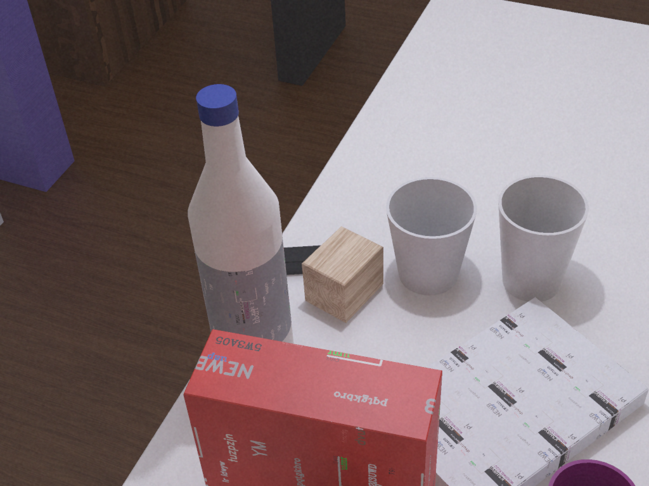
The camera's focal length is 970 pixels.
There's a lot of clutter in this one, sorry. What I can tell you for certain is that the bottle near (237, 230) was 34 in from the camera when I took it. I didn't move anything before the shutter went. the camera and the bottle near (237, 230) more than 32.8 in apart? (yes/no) Yes.
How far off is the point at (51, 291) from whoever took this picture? 93.5 in.
